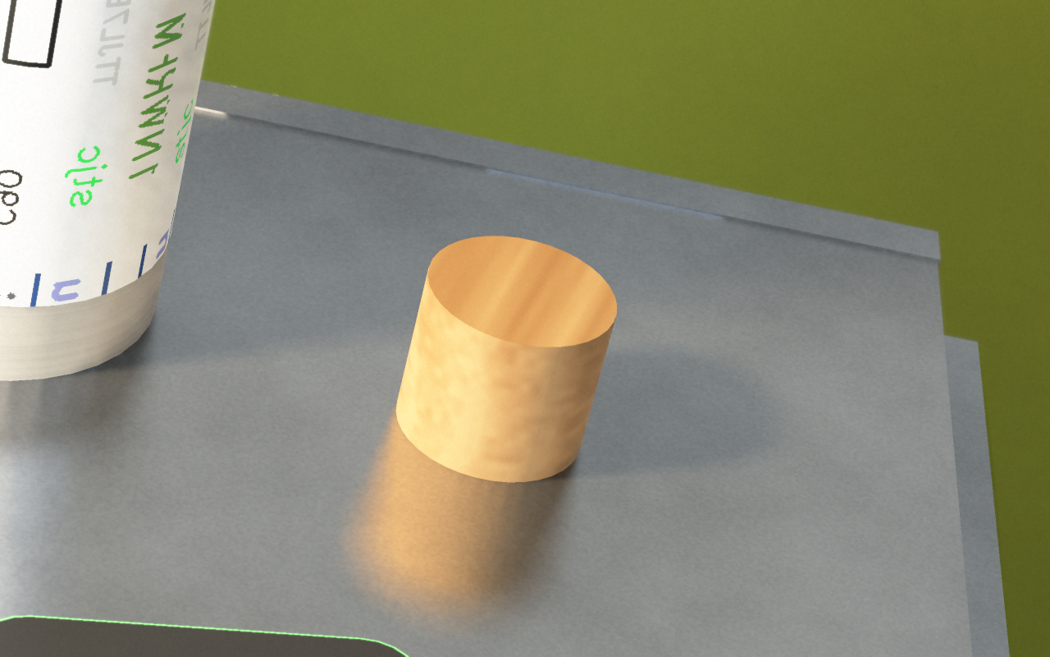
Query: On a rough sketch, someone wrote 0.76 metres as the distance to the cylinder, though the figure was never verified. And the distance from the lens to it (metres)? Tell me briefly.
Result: That's 0.618 metres.
